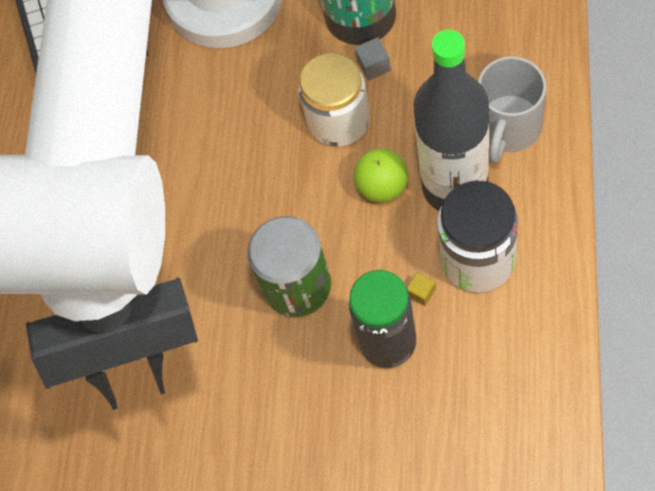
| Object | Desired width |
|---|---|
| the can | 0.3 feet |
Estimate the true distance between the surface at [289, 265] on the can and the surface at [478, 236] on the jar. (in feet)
0.6 feet.
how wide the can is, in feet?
0.2 feet.
